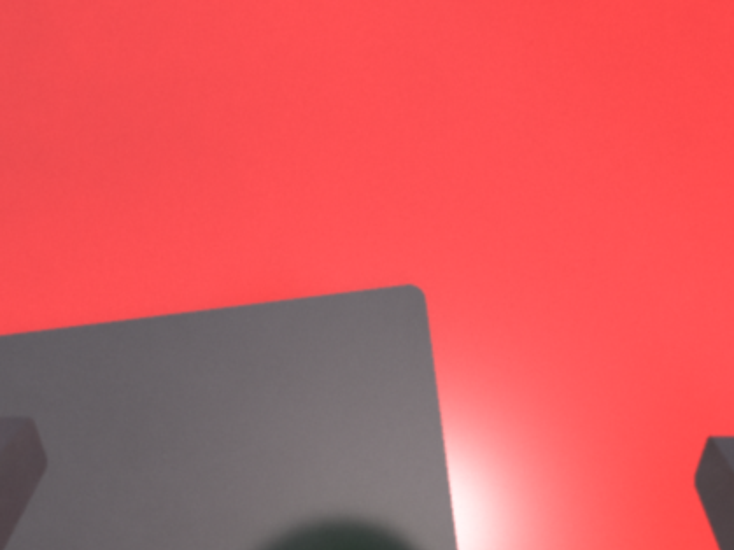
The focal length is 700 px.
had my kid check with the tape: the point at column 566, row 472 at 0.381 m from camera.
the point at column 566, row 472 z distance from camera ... 0.381 m.
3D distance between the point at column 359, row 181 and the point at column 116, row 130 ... 0.125 m.
